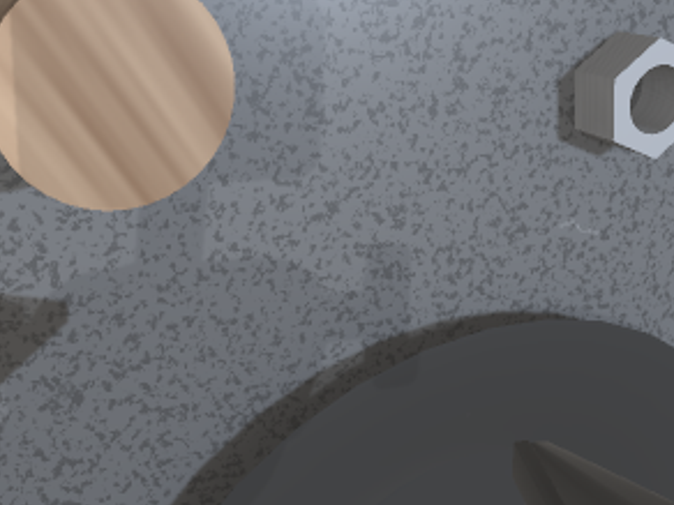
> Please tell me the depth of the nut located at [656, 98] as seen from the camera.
around 25.1 cm
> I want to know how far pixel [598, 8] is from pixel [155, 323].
around 15.9 cm
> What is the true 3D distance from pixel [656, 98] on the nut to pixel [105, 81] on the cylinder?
around 18 cm
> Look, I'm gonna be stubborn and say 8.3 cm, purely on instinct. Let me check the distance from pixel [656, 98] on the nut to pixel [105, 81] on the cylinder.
around 18 cm
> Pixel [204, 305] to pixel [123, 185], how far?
around 7.5 cm
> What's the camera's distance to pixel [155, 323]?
around 21.5 cm
